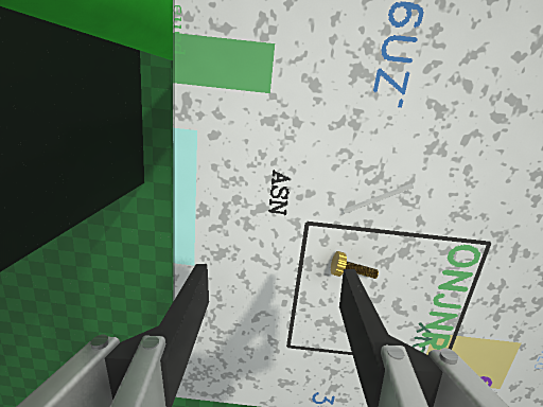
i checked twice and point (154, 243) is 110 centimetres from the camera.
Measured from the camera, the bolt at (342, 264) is 24.3 centimetres away.
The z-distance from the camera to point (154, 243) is 110 centimetres.
